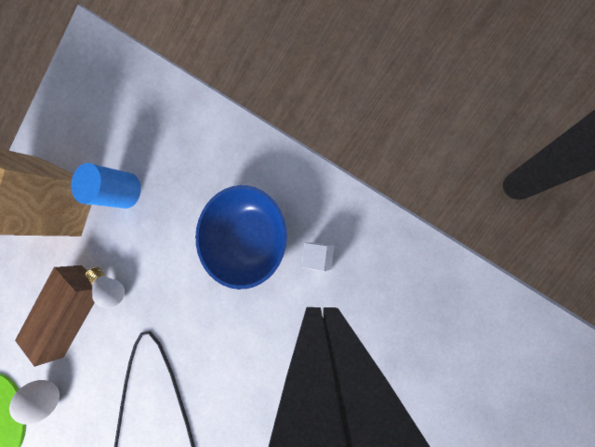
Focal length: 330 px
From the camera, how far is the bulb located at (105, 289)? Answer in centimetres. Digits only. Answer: 30.9
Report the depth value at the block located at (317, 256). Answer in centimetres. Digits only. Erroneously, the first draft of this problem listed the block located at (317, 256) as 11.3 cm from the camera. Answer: 24.3
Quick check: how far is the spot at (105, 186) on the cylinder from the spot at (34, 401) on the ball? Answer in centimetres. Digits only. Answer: 22.5
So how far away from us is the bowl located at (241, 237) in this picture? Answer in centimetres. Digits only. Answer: 28.4
